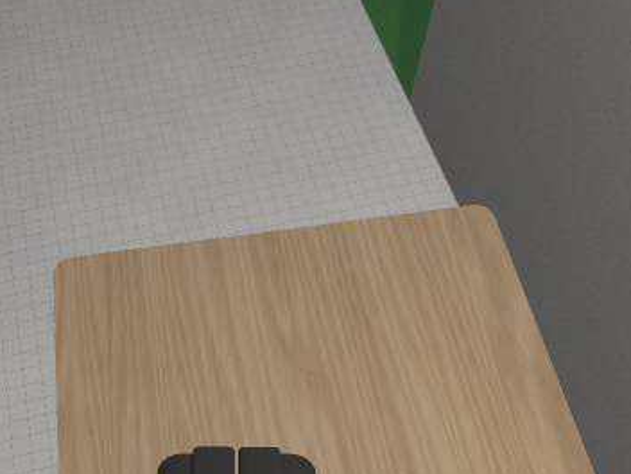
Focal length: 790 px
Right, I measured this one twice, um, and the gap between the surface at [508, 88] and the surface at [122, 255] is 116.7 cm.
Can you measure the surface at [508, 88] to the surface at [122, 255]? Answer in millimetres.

1167 millimeters

